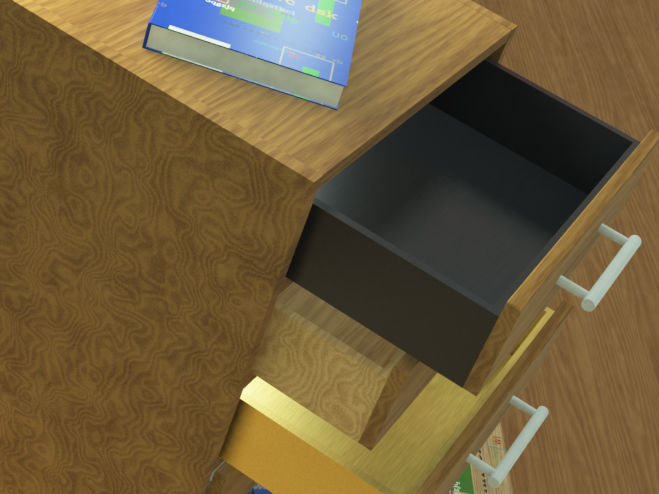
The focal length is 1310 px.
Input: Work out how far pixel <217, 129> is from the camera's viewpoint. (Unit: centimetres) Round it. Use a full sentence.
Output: The distance between the lens and pixel <217, 129> is 94 centimetres.
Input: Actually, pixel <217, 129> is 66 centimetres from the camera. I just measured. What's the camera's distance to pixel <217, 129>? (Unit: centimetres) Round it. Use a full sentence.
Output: Pixel <217, 129> sits 66 centimetres from the camera.
